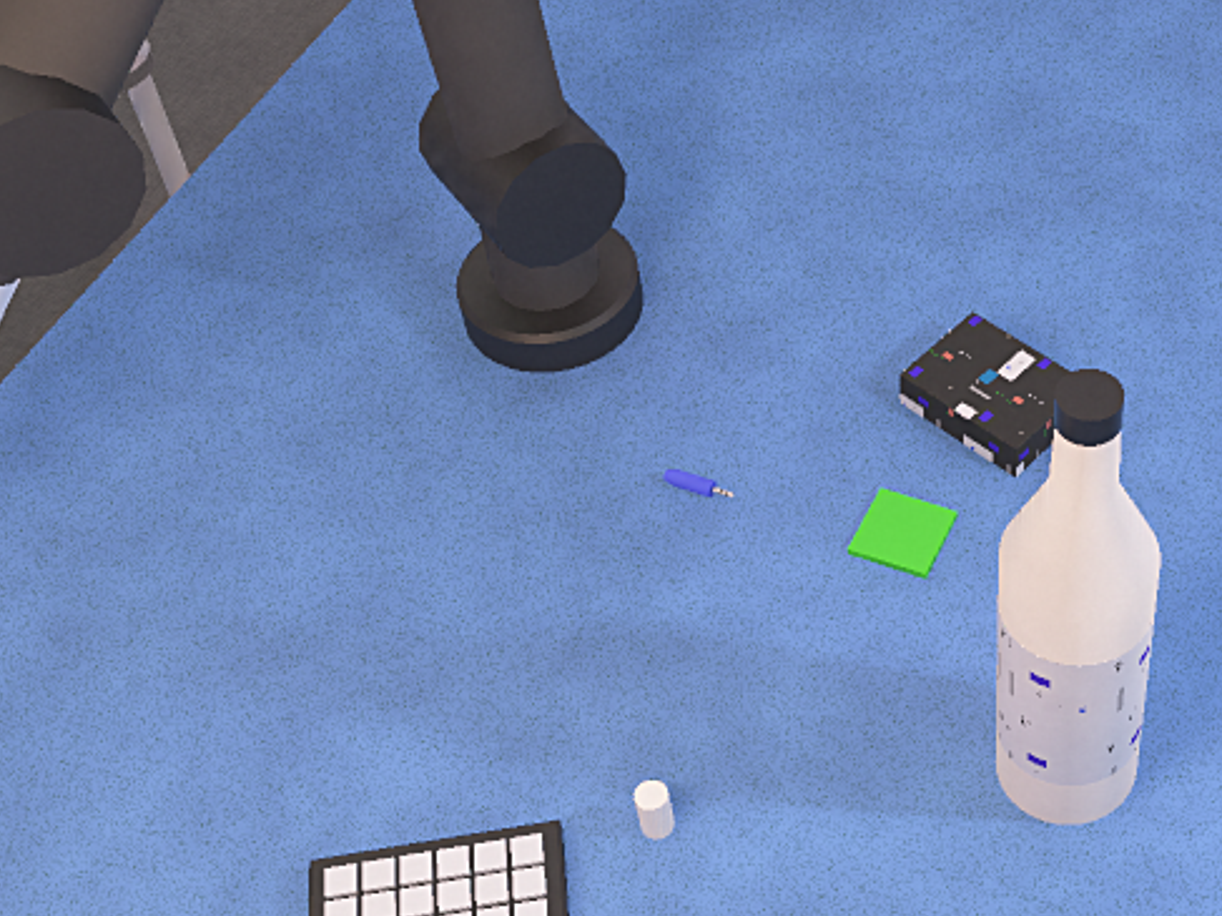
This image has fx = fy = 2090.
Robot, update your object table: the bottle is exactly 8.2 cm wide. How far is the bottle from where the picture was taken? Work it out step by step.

Physical span ≈ 8.2 cm (from the question)
Edges: (1000, 594), (1156, 599)
Span in pixels = √((1156 - 1000)² + (599 - 594)²) = 156 px
Depth = focal length × physical span / span in pixels = 2090 × 8.2 / 156 = 109.9 cm
